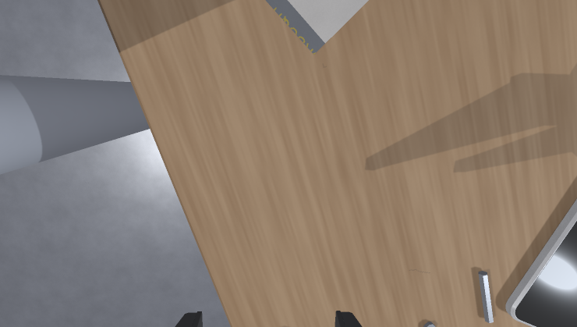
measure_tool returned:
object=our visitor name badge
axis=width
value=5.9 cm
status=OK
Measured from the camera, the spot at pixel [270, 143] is 19.5 cm away.
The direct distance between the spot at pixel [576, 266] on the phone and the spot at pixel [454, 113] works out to 13.2 cm.
